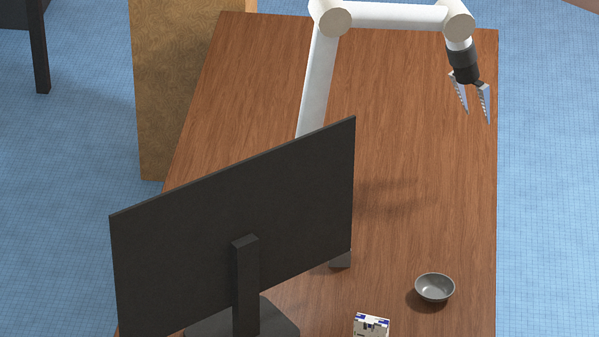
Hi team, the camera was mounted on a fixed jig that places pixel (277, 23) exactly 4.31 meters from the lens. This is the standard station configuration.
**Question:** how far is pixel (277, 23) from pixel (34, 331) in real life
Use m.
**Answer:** 1.19 meters

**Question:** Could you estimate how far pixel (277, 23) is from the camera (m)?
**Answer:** 4.31 meters

